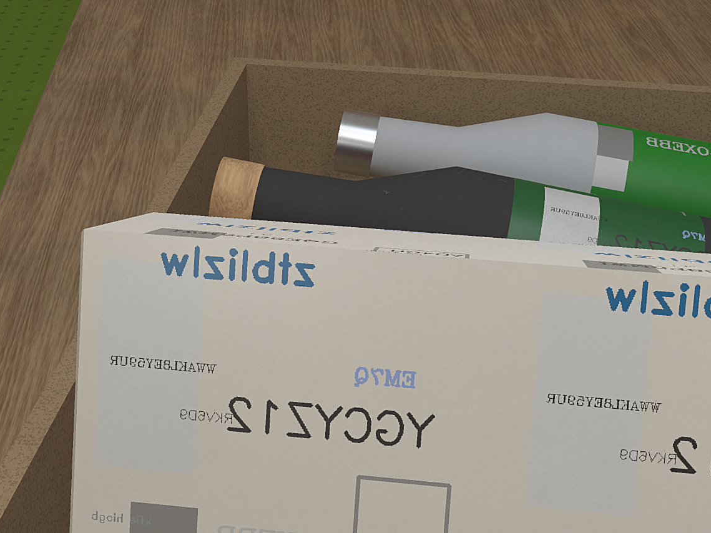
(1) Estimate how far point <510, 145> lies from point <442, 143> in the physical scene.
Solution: approx. 3.1 centimetres
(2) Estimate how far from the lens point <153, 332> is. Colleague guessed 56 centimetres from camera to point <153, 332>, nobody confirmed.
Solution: approx. 25.6 centimetres
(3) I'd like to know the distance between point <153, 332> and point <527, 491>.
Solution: approx. 8.5 centimetres
